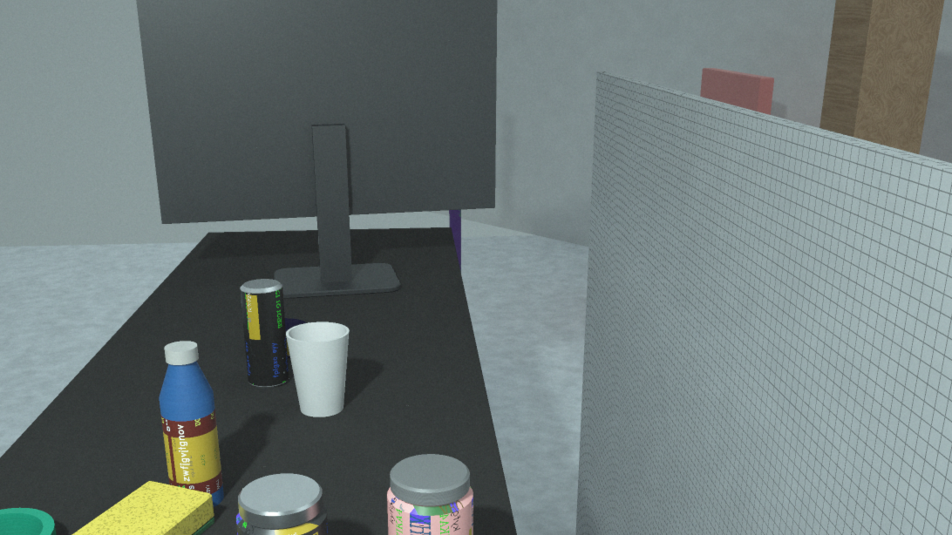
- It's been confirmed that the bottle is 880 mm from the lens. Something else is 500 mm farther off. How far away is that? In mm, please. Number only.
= 1380
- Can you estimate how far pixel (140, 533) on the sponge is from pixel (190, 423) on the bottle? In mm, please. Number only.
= 117
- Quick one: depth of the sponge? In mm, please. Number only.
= 814
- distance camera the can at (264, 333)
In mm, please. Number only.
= 1183
